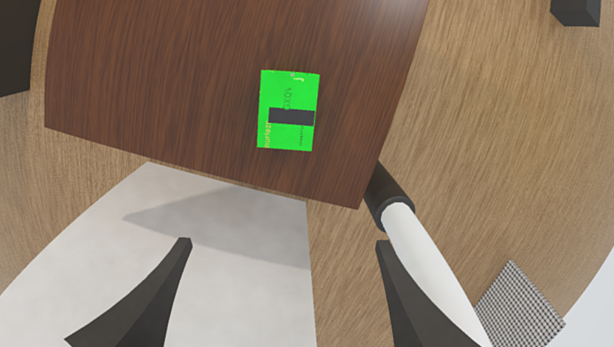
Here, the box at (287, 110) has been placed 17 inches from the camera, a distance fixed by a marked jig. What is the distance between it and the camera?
17 inches

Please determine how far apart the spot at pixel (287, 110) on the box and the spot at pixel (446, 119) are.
49.7 inches

